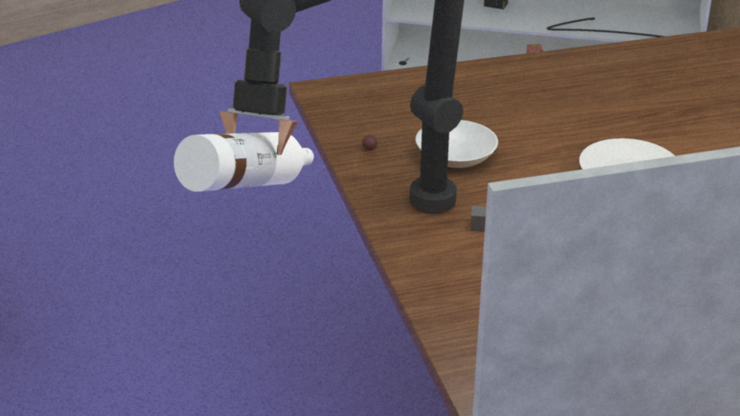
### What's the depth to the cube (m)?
2.48

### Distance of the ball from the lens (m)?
2.71

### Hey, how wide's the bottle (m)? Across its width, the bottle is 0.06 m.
0.06

